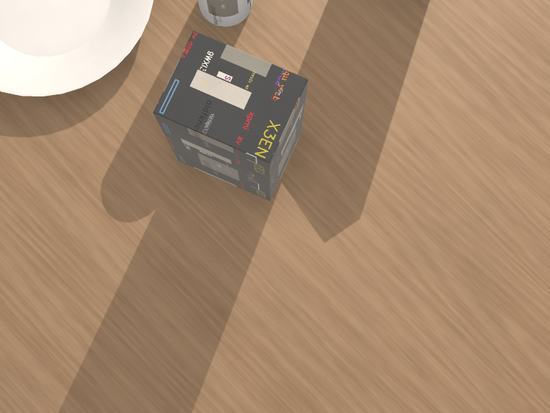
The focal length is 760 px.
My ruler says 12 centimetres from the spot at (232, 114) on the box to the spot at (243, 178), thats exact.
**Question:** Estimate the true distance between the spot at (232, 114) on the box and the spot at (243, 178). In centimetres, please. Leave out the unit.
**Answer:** 12

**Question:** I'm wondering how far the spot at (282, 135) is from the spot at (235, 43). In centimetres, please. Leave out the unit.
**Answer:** 23.4

